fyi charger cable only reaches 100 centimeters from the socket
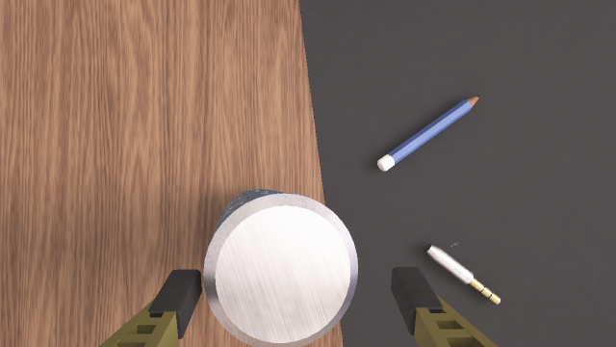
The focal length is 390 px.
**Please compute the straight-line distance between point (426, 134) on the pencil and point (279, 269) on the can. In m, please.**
0.183

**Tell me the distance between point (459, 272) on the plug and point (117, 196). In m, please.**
0.235

